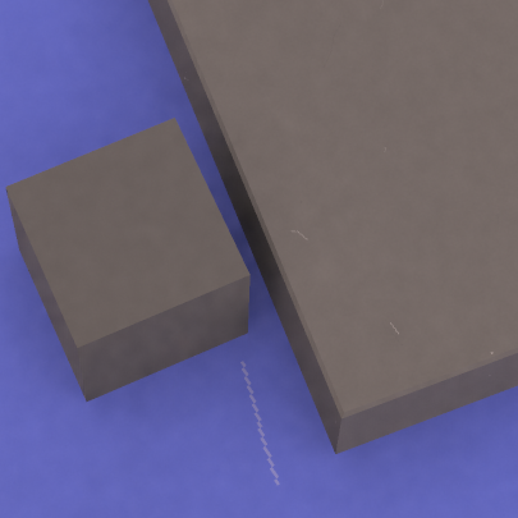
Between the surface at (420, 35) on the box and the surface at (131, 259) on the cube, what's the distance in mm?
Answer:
79
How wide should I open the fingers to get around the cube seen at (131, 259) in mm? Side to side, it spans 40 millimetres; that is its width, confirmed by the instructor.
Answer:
40
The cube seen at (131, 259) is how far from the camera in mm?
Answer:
475
